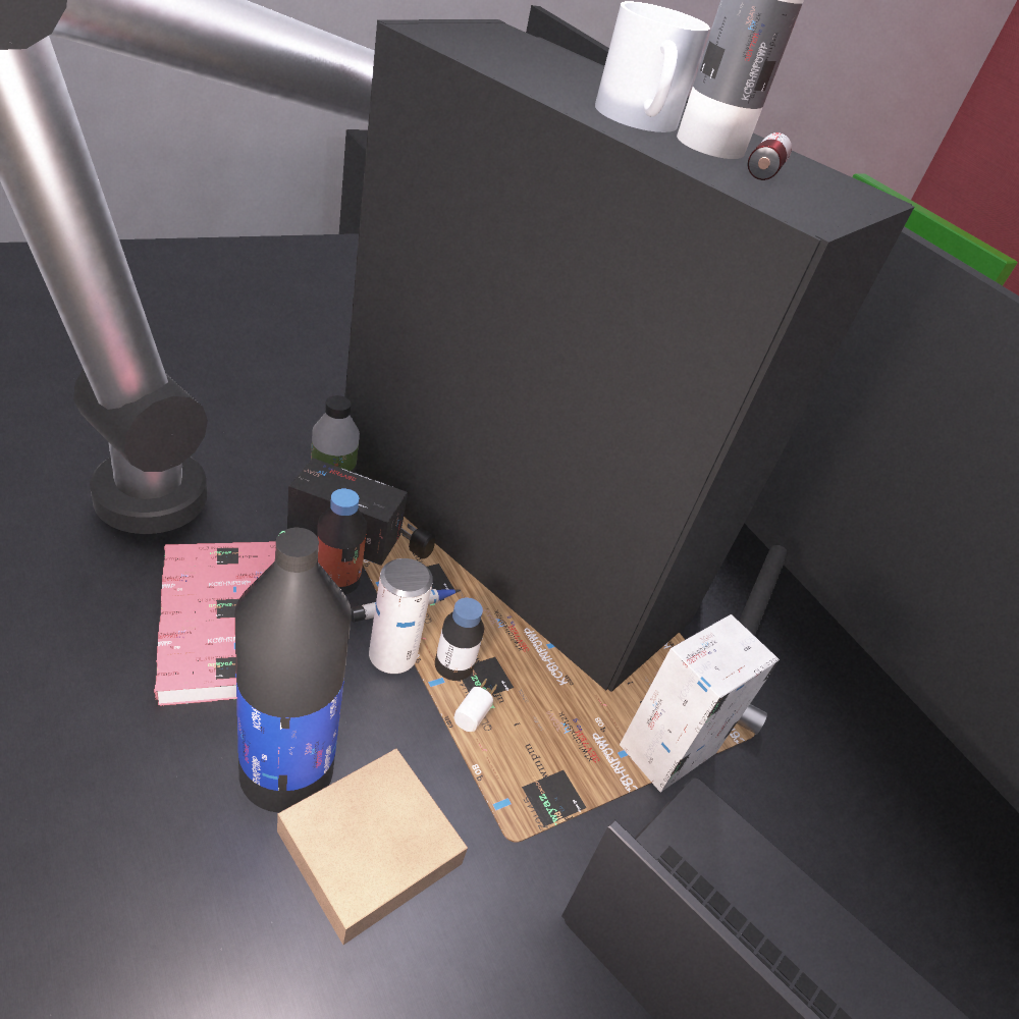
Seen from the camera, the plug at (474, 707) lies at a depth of 84.6 centimetres.
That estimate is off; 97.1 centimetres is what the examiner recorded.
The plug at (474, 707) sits 97.1 centimetres from the camera.
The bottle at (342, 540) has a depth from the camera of 103.6 centimetres.
